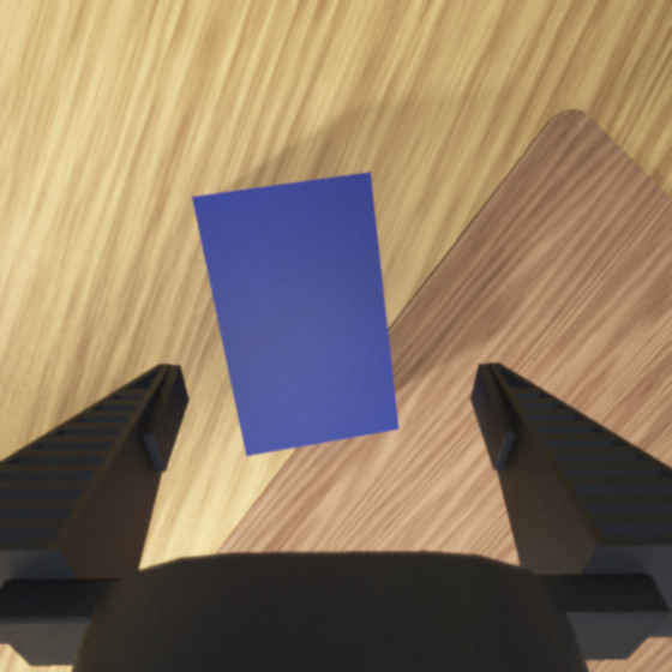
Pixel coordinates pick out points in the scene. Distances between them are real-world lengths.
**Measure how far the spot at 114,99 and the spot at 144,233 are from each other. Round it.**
About 4 cm.

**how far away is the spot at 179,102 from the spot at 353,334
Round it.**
About 10 cm.

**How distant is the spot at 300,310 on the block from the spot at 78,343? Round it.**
About 9 cm.

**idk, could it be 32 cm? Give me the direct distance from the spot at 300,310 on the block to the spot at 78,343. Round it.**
About 9 cm.

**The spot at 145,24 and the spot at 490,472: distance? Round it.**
About 21 cm.

